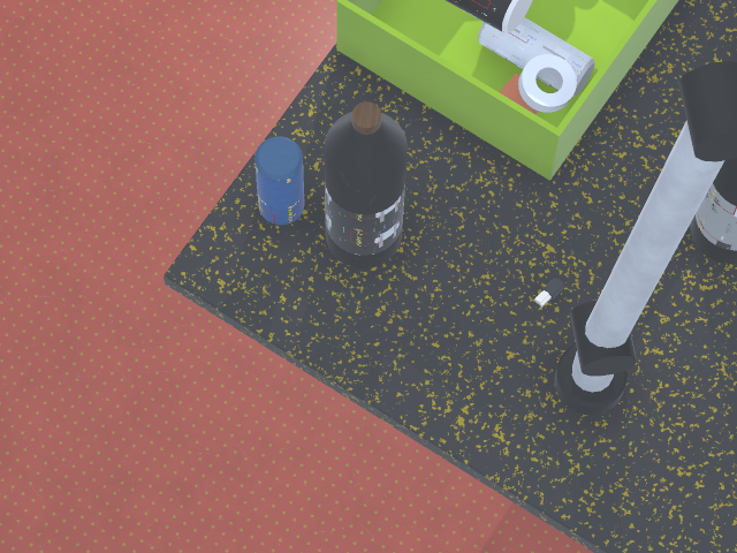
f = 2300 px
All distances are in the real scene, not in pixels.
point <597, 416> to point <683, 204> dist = 0.54 m
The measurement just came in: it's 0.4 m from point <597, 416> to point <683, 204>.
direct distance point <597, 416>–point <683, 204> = 0.4 m
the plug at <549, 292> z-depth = 1.92 m
